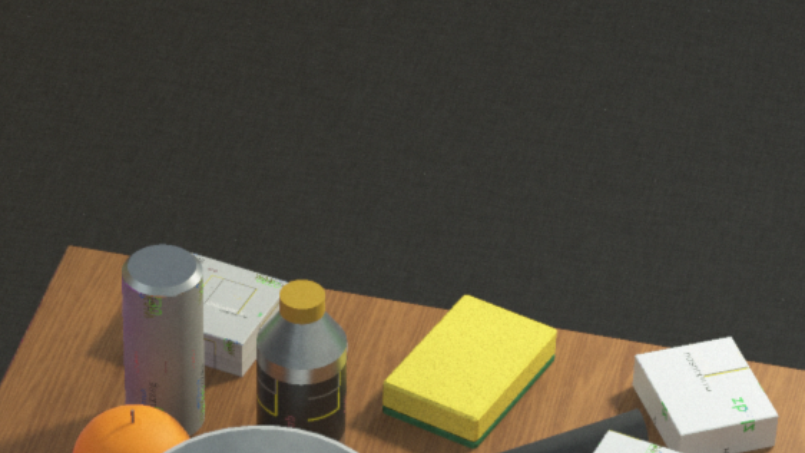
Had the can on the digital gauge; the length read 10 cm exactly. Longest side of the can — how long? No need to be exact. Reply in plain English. 10 cm.
